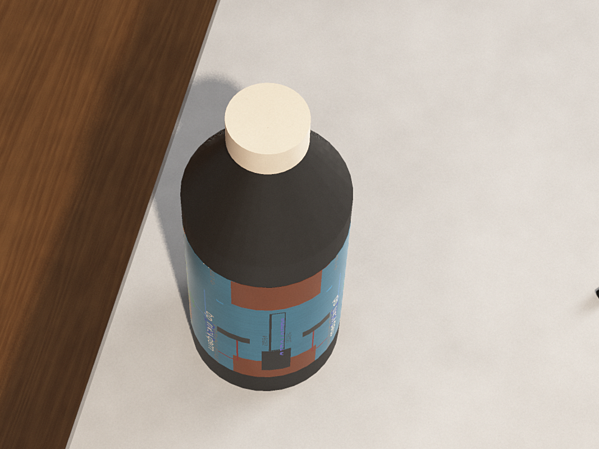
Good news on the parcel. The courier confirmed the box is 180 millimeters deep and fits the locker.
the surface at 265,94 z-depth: 533 millimeters
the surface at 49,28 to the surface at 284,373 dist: 930 millimeters
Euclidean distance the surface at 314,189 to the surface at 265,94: 40 millimeters
